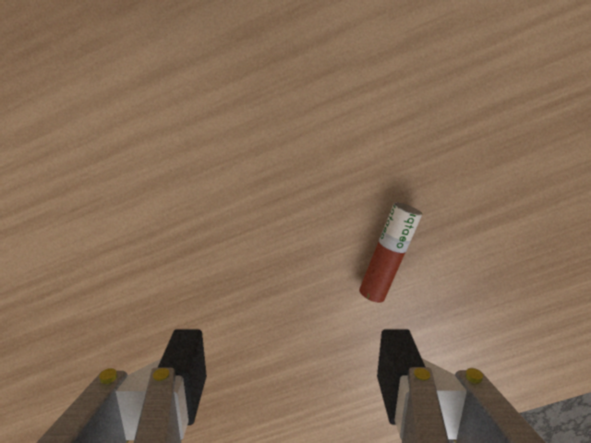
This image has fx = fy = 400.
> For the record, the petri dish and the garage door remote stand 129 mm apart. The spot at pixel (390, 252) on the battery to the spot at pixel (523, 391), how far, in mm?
About 180 mm
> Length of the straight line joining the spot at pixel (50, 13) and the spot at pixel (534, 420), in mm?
About 1522 mm
